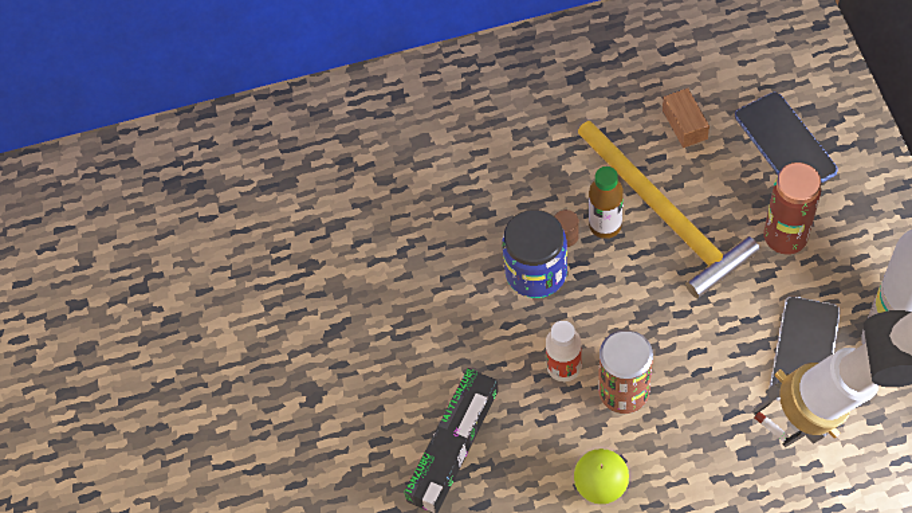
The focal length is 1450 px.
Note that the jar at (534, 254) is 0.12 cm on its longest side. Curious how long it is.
0.12 cm can't be right. It looks like about 0.12 m.
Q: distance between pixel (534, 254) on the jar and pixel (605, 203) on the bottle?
Straight line: 0.13 m.
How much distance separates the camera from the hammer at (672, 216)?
Around 1.99 m.
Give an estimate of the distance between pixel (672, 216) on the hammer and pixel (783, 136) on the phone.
About 0.22 m.
